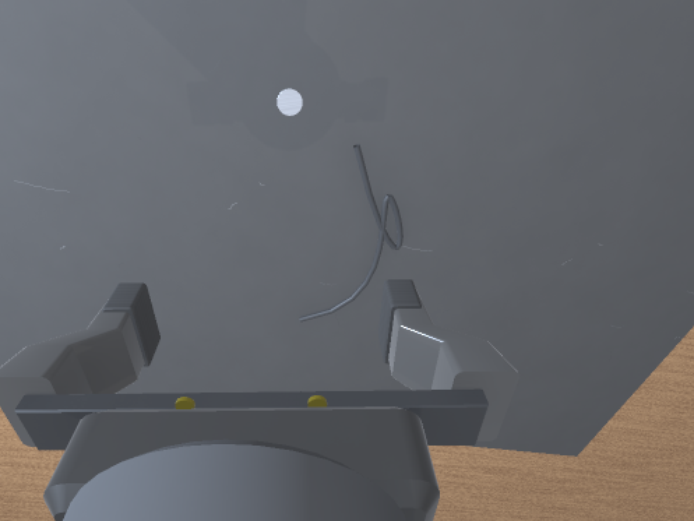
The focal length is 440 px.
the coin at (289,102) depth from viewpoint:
0.37 metres
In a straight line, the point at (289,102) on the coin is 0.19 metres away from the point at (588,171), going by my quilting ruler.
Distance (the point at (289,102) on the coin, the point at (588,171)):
0.19 metres
